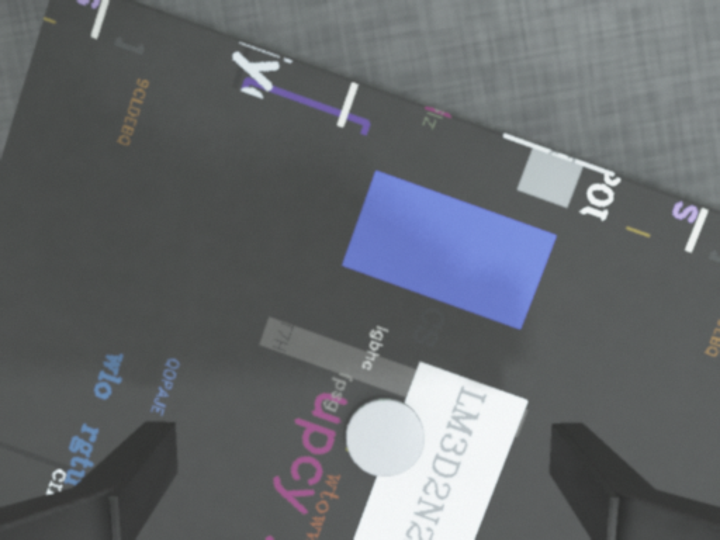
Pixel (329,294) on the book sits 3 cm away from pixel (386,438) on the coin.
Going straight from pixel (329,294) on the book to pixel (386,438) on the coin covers 3 cm.
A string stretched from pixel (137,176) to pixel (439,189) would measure 6 cm.
